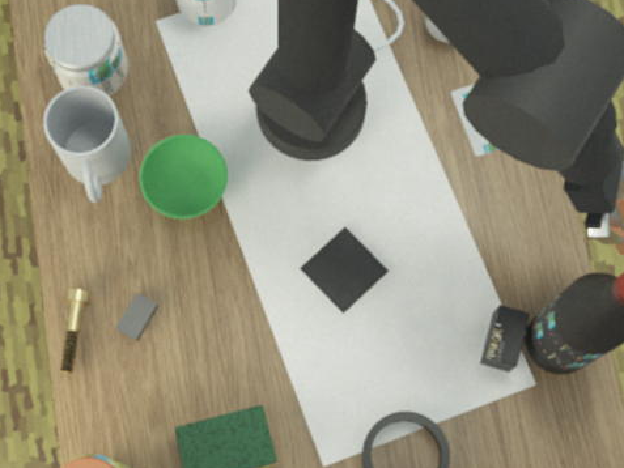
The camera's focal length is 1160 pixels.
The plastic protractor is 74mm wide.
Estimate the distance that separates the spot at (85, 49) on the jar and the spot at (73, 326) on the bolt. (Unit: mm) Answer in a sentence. The 3D distance between the spot at (85, 49) on the jar and the spot at (73, 326) on the bolt comes to 310mm.
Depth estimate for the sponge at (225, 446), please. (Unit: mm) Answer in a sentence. The camera sees the sponge at (225, 446) at a depth of 1238mm.
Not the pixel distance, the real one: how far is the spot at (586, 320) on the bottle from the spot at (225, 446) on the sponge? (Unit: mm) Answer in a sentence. The spot at (586, 320) on the bottle and the spot at (225, 446) on the sponge are 403mm apart.
